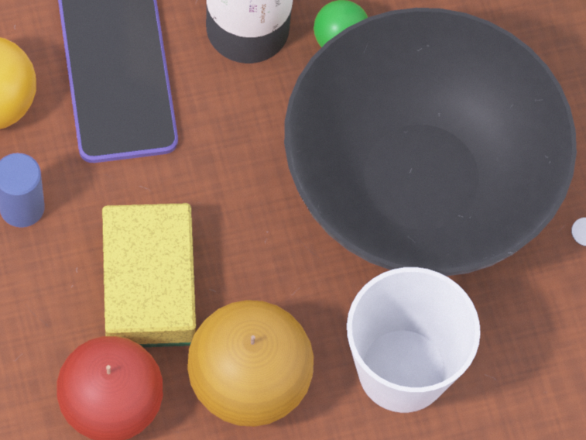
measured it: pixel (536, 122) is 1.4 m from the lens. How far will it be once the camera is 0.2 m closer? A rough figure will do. That would be 1.2 m.
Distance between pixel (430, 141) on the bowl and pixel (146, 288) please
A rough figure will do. 0.2 m
